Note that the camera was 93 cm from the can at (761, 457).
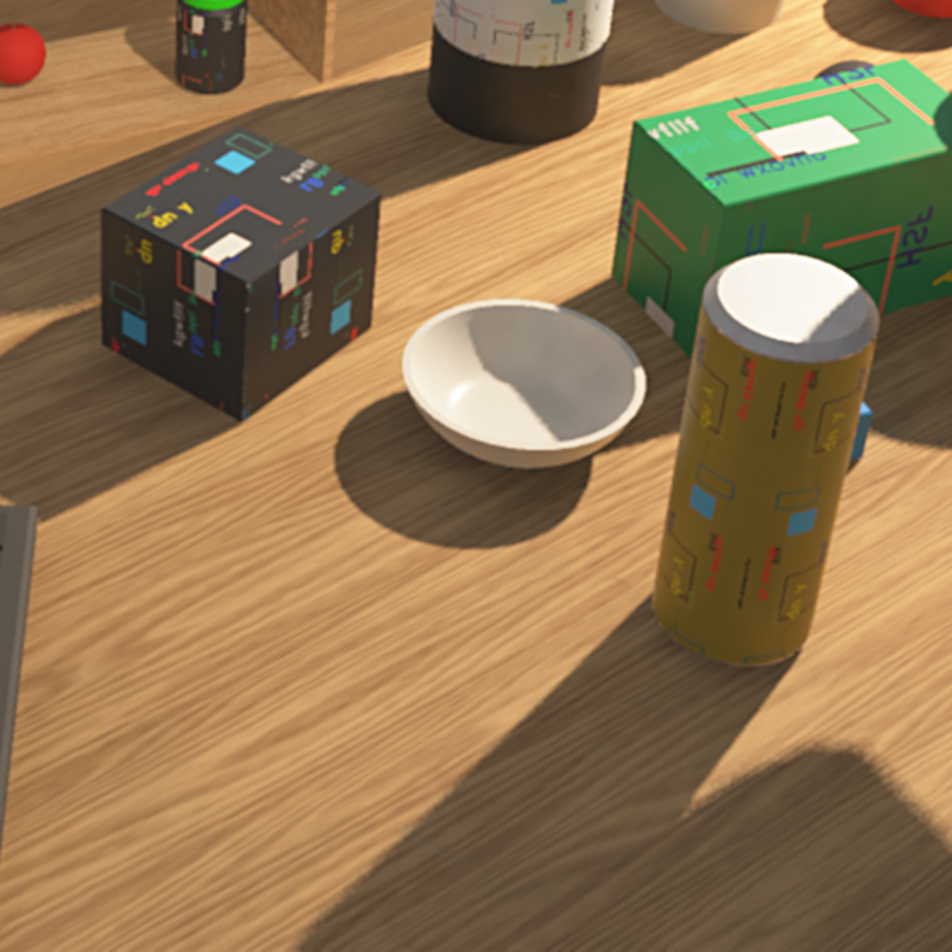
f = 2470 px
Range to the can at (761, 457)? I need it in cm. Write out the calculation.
Distance from the camera = 93.0 cm (given)
So the depth is 93.0 cm.
